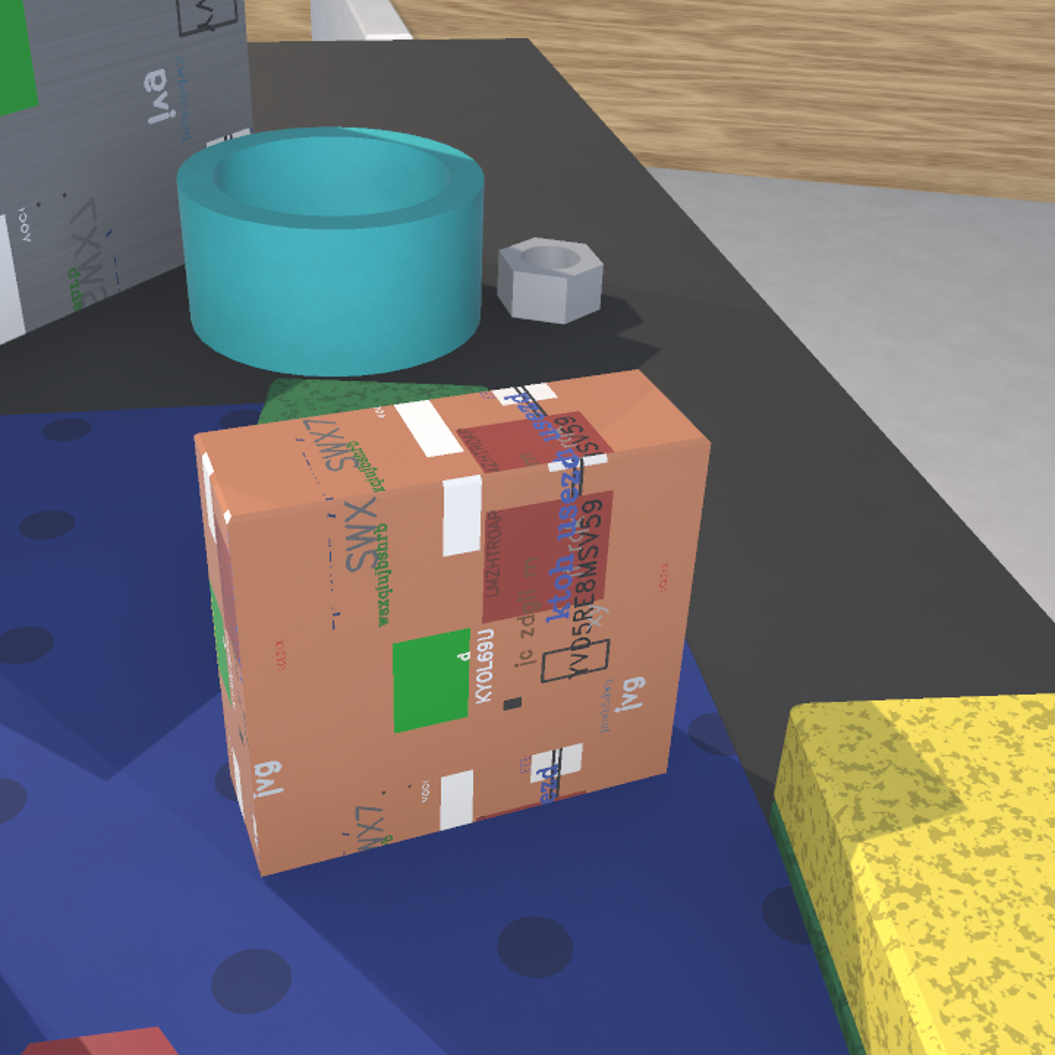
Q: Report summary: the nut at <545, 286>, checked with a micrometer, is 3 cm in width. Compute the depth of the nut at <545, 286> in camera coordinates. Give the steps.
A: Physical span ≈ 3.0 cm, as given
Opposite edges: (498, 276), (602, 284)
Span in the image = √((602 − 498)² + (284 − 276)²) = 104 px
Focal length ≈ 1350 px
Depth = focal length × physical span / span in the image = 1350 × 3.0 / 104 = 38.9 cm
